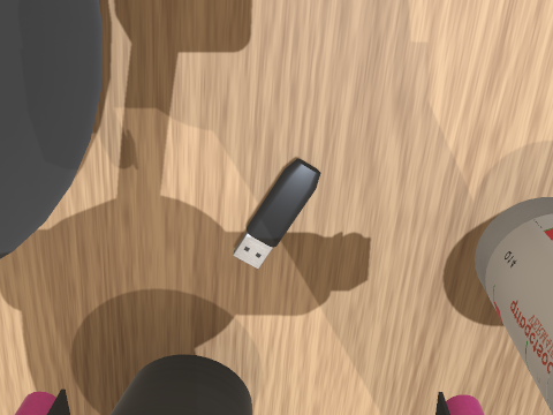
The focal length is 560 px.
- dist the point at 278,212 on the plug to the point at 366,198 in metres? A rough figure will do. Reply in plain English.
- 0.04 metres
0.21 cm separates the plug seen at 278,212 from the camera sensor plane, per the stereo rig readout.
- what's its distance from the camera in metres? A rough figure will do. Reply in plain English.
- 0.21 cm can't be right. It looks like about 0.21 metres.
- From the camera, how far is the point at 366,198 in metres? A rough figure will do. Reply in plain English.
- The depth is 0.22 metres.
